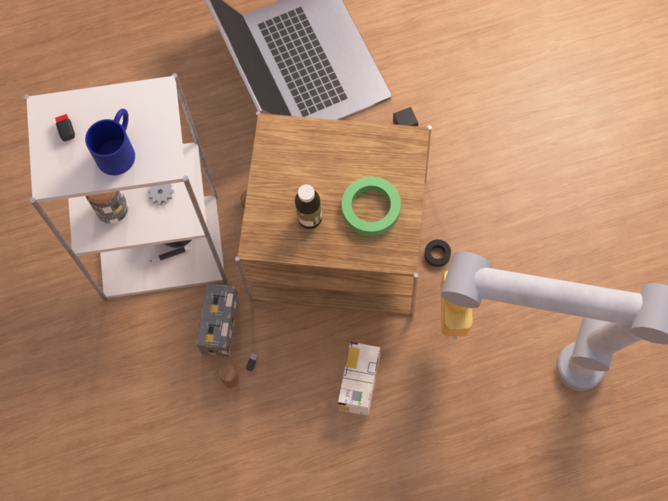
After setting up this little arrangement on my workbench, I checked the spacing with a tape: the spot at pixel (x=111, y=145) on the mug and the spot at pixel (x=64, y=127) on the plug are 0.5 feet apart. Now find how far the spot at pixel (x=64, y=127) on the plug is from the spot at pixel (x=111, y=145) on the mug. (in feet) 0.5 feet
